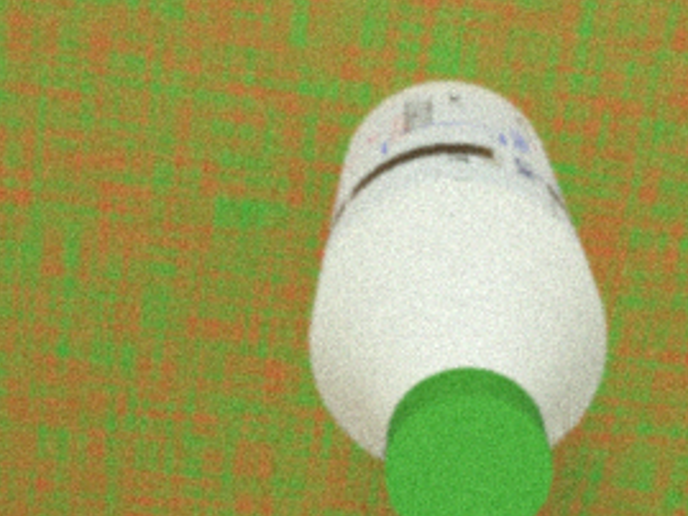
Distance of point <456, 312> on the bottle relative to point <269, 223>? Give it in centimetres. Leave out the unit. 18
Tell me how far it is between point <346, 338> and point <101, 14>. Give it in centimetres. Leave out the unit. 18
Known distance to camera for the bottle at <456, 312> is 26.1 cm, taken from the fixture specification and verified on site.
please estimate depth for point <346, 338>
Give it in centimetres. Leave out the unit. 27.8
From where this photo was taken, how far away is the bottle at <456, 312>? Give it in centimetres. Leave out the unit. 26.1
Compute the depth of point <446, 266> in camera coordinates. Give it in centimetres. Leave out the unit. 27.1
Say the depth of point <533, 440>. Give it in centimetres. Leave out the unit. 23.4
